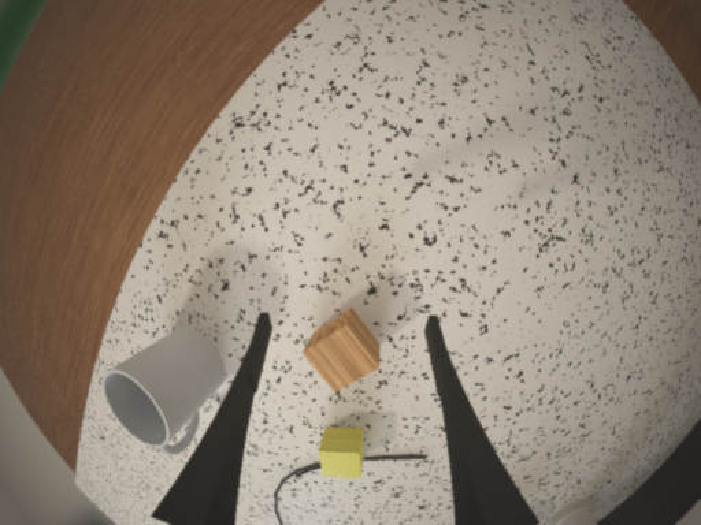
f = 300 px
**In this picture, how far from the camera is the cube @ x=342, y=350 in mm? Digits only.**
214

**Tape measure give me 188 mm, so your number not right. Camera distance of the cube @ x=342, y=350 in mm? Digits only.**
188

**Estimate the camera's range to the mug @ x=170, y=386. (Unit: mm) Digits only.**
172

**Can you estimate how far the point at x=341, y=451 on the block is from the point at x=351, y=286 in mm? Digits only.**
135

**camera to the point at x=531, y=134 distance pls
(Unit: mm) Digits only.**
185

